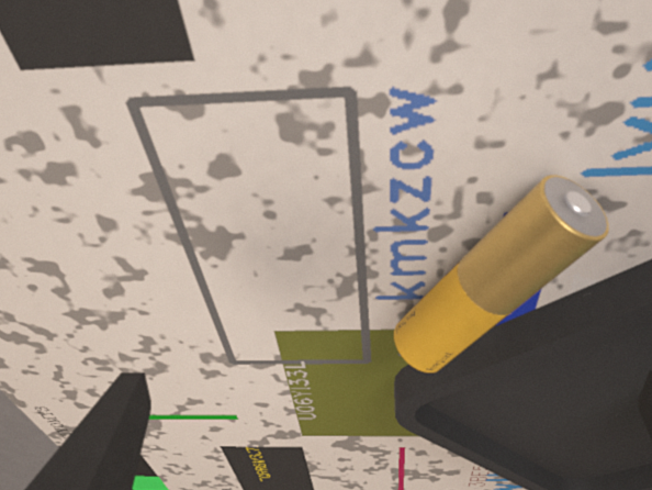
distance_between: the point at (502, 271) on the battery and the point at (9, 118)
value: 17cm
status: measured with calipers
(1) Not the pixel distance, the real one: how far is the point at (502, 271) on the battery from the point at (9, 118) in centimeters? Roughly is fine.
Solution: 17cm
